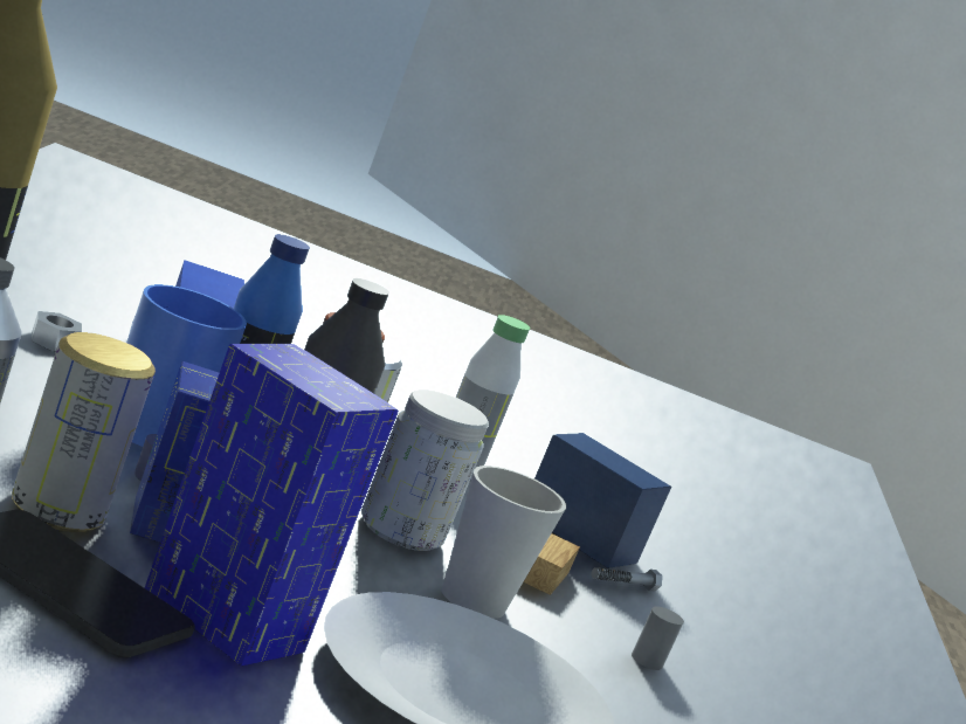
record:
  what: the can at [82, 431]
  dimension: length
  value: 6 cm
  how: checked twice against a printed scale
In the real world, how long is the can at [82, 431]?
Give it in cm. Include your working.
Actual size = 6.0 cm (as stated)
Answer: 6.0 cm
